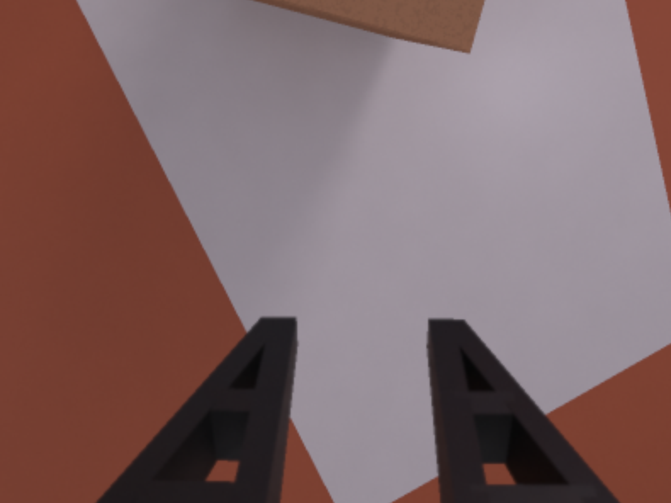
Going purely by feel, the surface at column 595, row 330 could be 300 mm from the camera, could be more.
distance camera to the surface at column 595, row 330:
391 mm
